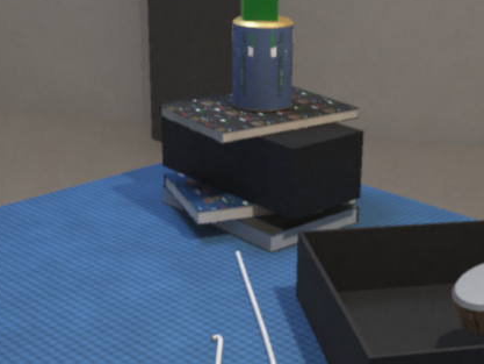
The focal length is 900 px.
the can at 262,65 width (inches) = 3
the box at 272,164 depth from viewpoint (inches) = 41
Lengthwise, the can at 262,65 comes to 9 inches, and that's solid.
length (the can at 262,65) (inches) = 9
